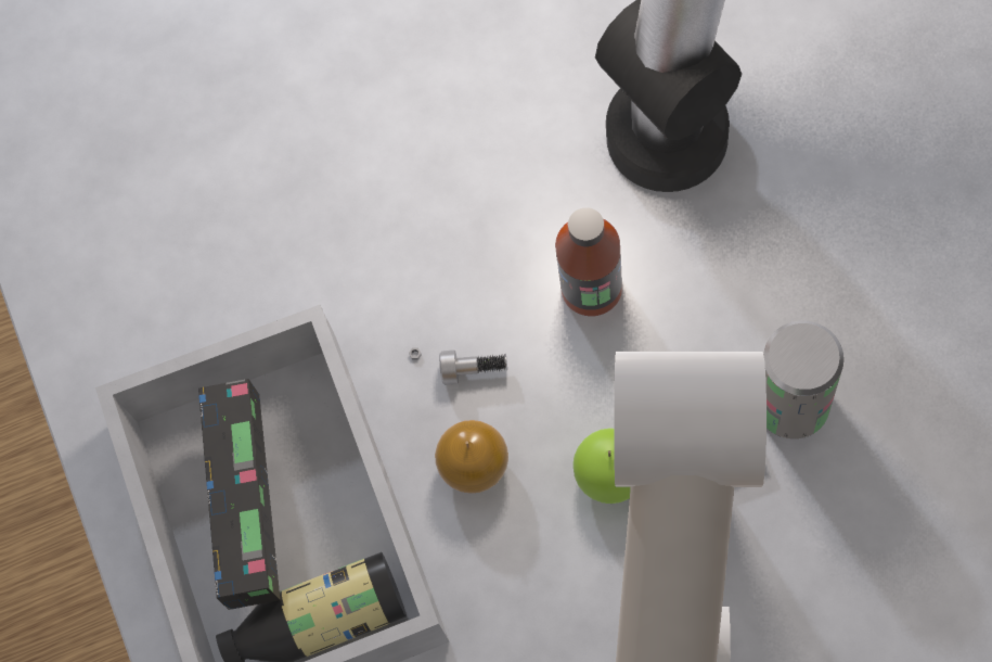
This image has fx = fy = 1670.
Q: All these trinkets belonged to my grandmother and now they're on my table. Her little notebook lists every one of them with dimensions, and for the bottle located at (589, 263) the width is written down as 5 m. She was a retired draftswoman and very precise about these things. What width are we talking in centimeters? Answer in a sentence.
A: 5 m can't be right. It looks like about 5 cm.
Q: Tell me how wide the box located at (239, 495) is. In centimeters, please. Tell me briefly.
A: Approximately 5 cm.
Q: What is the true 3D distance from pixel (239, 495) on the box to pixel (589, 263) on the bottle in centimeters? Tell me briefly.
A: roughly 35 cm
